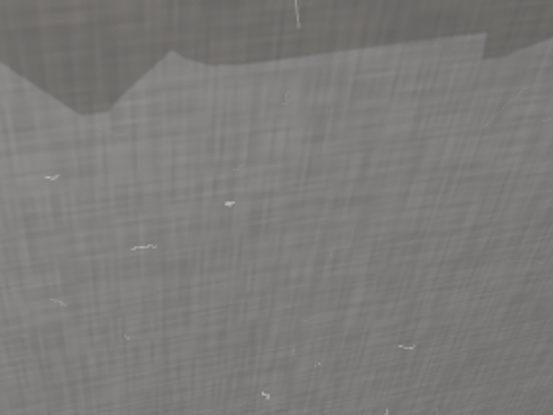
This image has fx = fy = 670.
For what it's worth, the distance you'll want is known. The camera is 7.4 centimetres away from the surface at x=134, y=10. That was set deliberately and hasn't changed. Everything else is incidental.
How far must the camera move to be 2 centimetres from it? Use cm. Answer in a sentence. That would be 5.4 centimetres.
